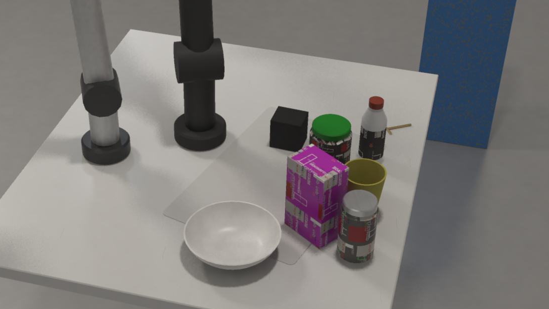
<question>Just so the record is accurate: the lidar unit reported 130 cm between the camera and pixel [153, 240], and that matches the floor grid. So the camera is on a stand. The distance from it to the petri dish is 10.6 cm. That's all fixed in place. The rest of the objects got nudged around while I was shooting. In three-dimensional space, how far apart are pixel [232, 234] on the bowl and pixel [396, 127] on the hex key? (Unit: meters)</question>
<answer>0.37 meters</answer>
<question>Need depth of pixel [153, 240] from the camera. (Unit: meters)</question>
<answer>1.3 meters</answer>
